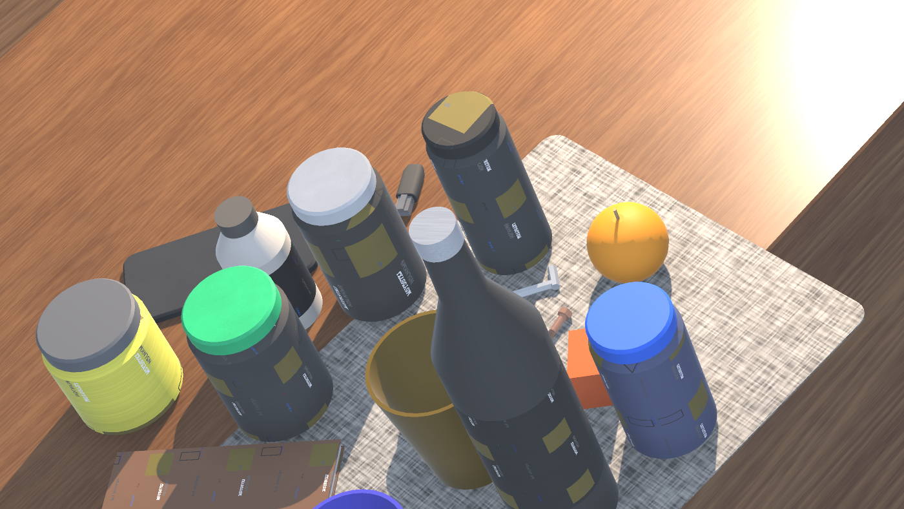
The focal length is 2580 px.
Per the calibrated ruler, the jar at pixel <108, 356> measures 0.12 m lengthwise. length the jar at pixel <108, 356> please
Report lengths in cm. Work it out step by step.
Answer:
Physical span = 12.0 cm, as given
Answer: 12.0 cm
